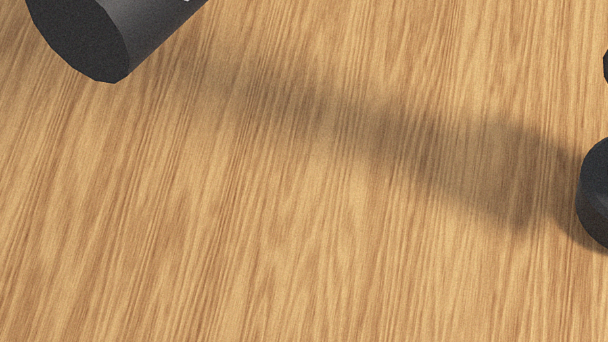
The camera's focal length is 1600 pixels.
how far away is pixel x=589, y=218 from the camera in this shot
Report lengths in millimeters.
1009
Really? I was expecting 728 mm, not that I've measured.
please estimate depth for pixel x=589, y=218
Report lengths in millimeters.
1009
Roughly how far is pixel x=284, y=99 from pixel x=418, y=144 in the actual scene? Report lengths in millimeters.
99
